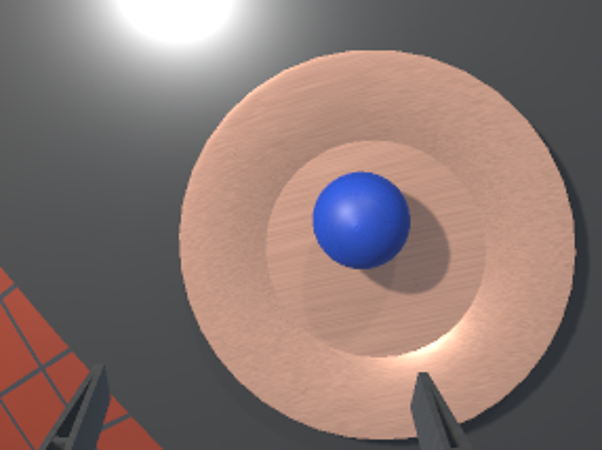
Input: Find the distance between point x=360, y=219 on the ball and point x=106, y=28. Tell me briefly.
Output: 163 millimetres
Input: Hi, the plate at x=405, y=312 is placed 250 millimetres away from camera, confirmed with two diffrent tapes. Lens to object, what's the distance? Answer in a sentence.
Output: I'll go with the given 250 millimetres.
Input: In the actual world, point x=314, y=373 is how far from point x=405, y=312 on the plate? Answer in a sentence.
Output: I get 51 millimetres.
